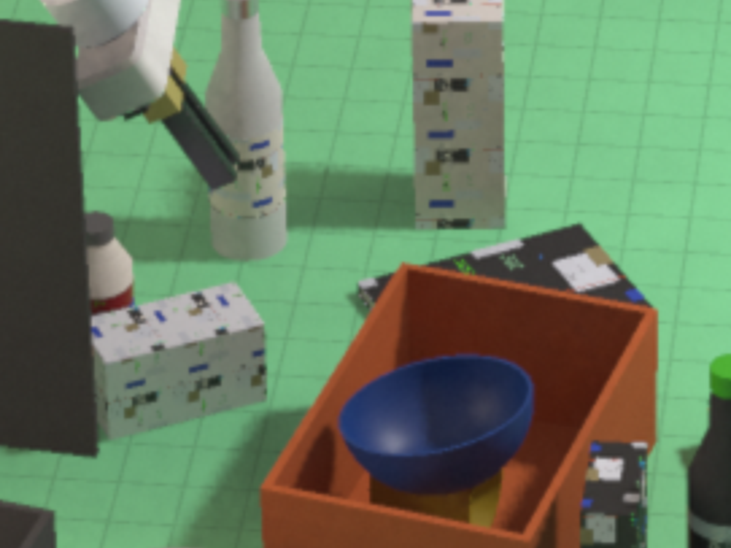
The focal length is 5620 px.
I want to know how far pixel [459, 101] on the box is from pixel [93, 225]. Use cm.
Around 33 cm.
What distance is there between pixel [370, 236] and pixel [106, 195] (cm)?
Around 22 cm.
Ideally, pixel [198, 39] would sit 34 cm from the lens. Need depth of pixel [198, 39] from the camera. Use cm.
Around 471 cm.
